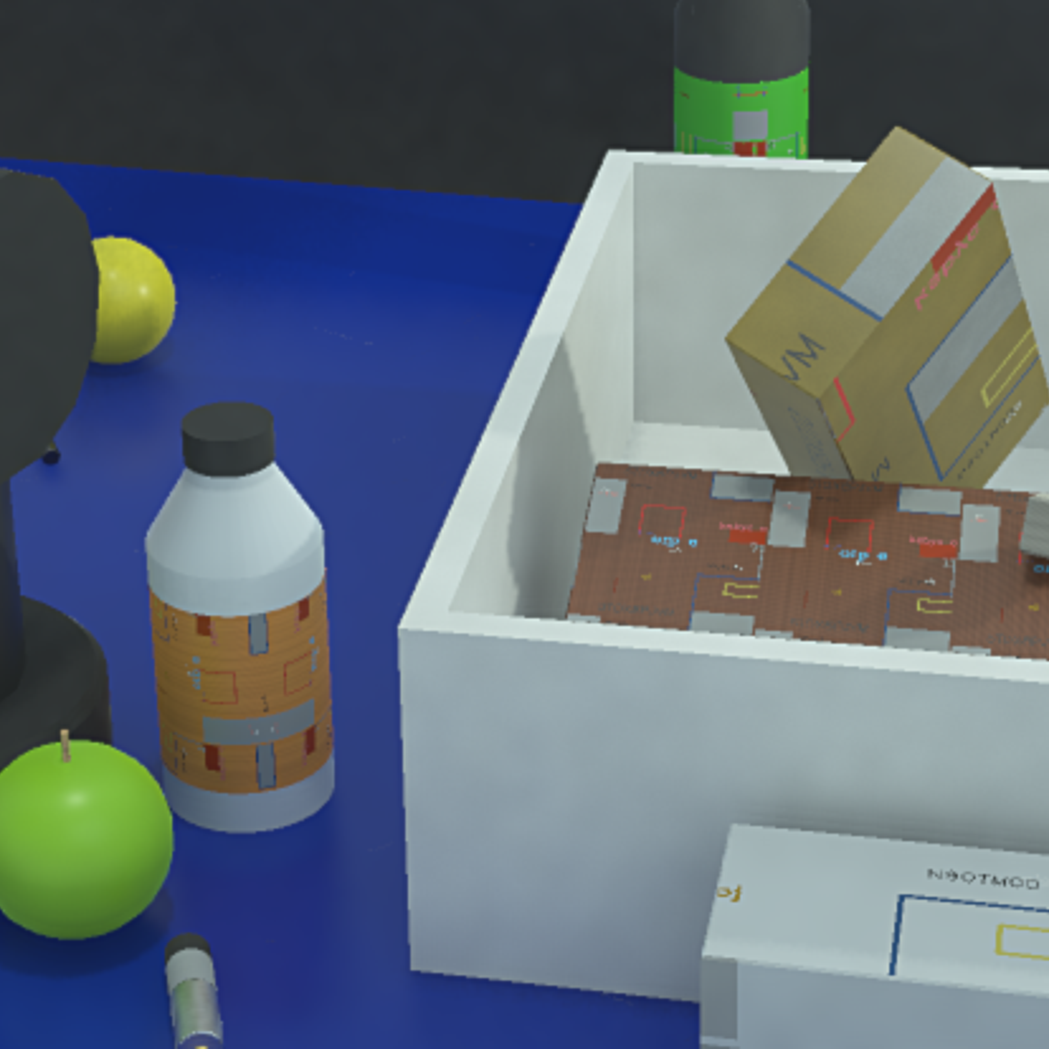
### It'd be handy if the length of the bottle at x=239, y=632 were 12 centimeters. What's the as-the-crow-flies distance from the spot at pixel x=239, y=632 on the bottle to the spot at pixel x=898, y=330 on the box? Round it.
24 centimeters.

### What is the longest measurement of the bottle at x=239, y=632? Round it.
14 centimeters.

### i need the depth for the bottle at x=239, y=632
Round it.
96 centimeters.

